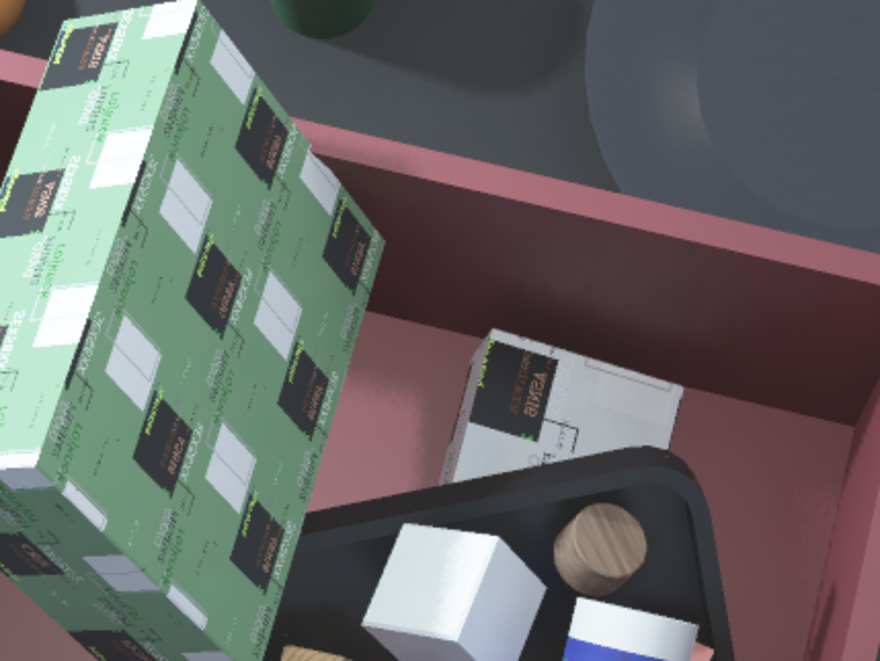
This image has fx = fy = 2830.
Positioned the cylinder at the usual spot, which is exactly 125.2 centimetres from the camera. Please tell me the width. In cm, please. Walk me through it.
Distance from the camera = 125.2 cm (given)
Opposite edges: (567, 582), (631, 518)
Apparent span = sqrt((631 - 567)^2 + (582 - 518)^2) = 91 px
Actual span = distance from the camera * apparent span / focal length = 125.2 * 91 / 2830 = 4.0 cm
